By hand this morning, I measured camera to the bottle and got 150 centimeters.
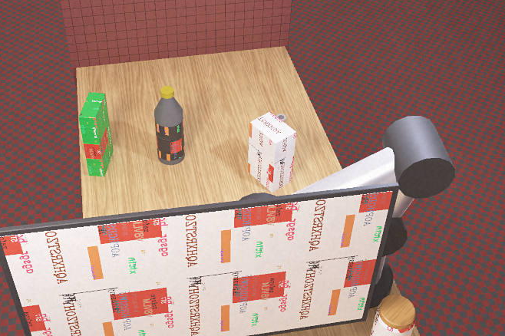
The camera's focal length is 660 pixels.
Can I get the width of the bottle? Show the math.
Depth = 150.0 cm, as given
Edge pixels: (155, 126), (183, 124)
Span in pixels = √((183 − 155)² + (126 − 124)²) = 28 px
Physical span = depth × span in pixels ÷ focal length = 150.0 × 28 ÷ 660 = 6.4 cm
